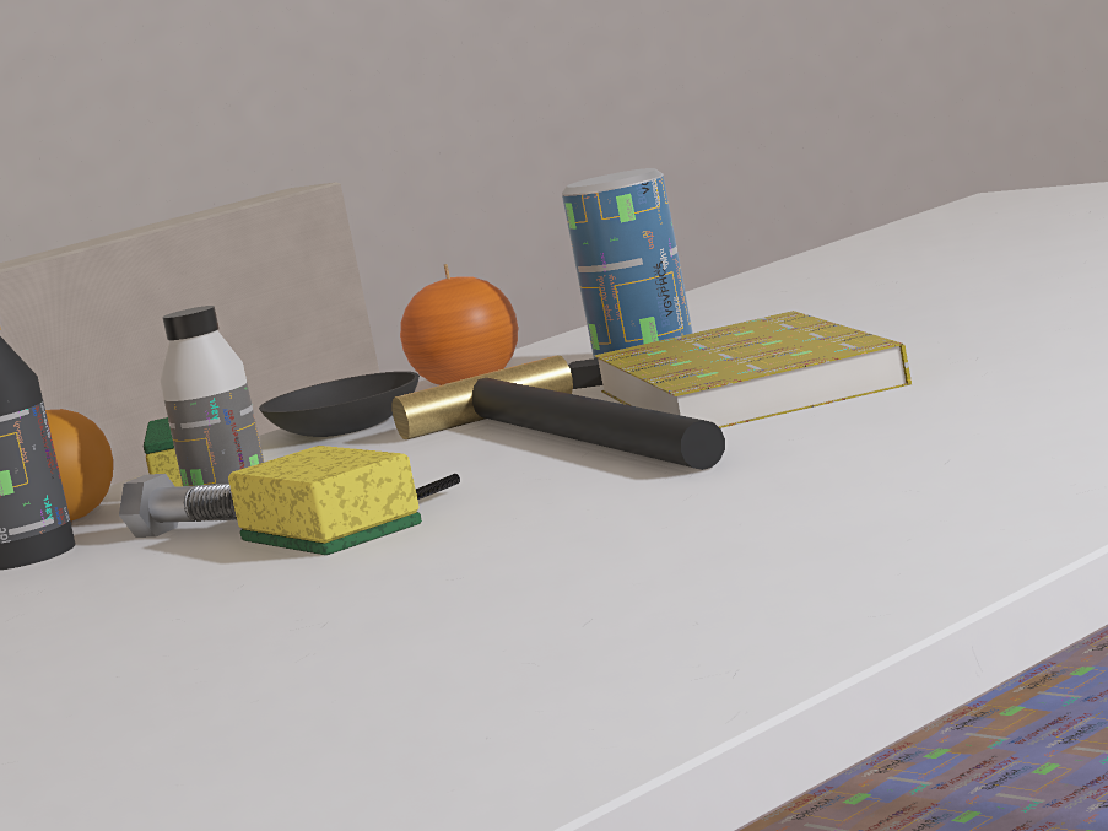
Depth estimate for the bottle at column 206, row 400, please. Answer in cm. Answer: 129.6 cm
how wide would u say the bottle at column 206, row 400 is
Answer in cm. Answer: 4.6 cm
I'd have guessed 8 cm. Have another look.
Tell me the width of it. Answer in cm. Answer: 4.6 cm
